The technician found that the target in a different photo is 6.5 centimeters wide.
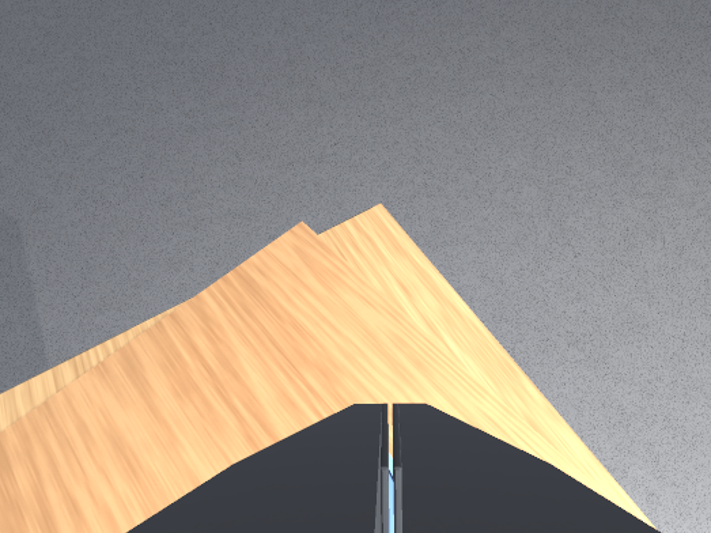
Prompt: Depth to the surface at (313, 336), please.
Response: 42 centimeters

